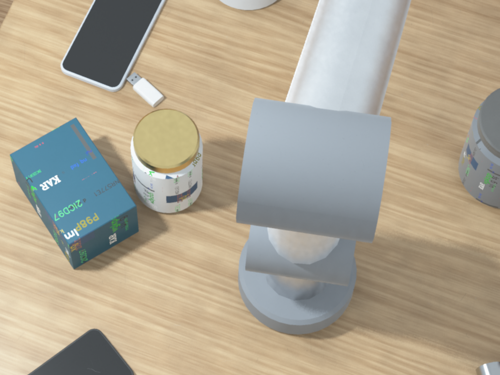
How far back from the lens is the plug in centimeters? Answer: ~166 centimeters
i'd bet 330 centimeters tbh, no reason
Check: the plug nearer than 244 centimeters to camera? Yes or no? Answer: yes
